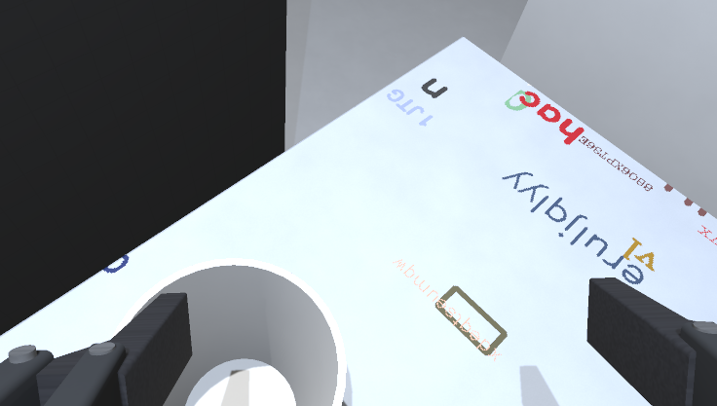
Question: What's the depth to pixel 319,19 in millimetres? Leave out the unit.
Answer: 1424

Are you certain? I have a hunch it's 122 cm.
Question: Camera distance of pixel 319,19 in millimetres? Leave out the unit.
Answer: 1424

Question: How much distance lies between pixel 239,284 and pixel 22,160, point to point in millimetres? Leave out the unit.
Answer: 389

